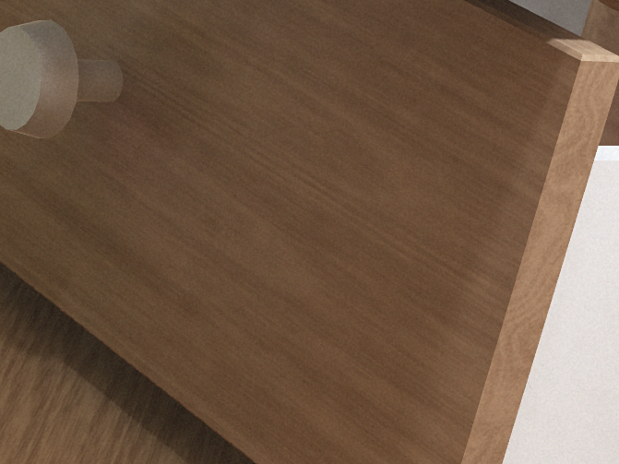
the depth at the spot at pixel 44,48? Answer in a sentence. I'd say 57cm.
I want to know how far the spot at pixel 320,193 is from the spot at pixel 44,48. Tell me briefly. Around 8cm, point to point.
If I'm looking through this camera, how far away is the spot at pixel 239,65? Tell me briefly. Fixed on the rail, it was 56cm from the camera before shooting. 56cm, as you mentioned.
